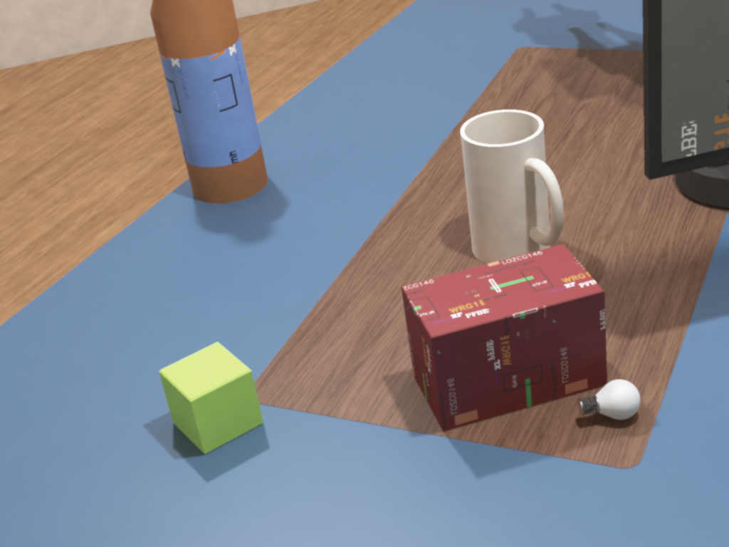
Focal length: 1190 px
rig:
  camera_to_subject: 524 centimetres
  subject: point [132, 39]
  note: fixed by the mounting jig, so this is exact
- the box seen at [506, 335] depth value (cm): 94.4
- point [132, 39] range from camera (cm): 524
